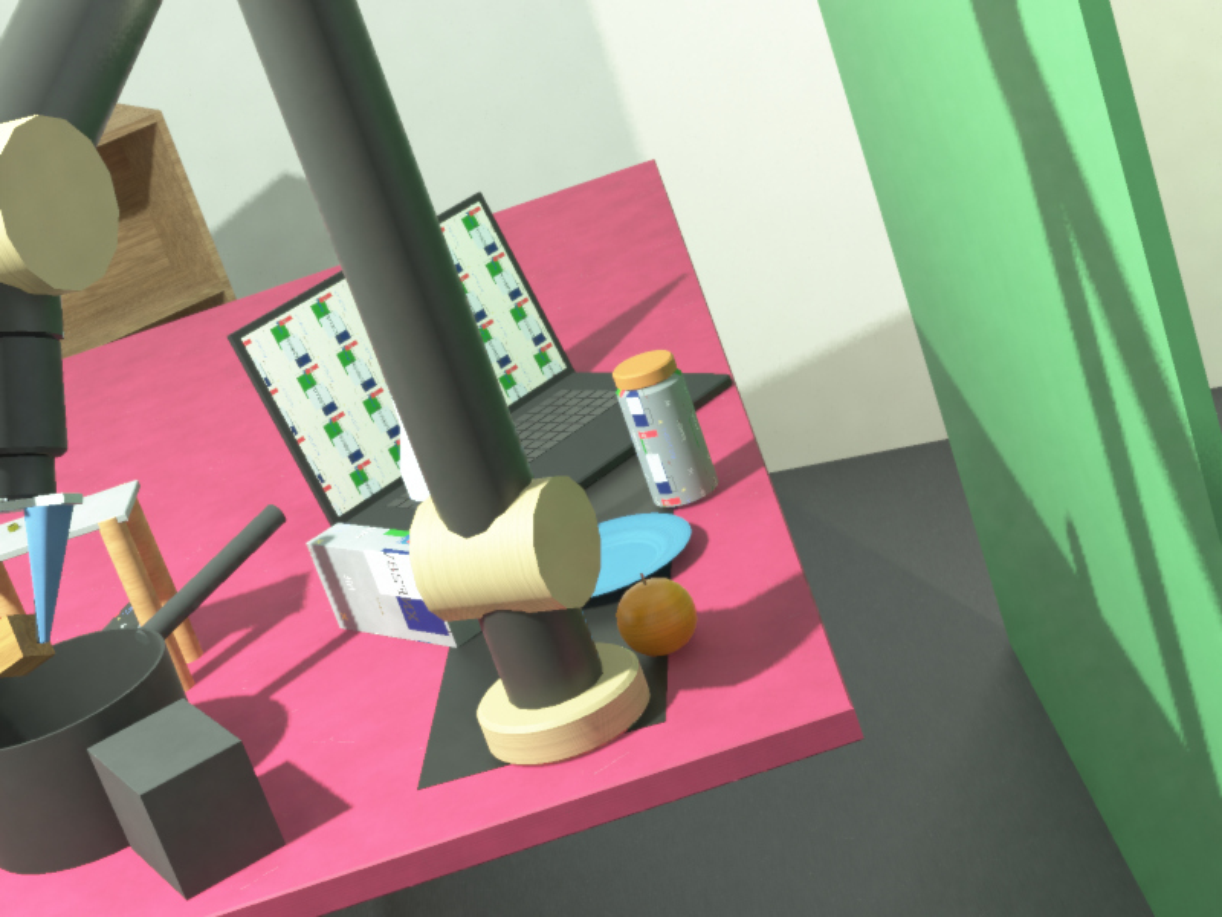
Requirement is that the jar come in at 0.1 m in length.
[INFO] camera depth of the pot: 2.12 m
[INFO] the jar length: 0.14 m
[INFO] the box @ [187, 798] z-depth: 1.84 m
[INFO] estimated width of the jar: 0.06 m
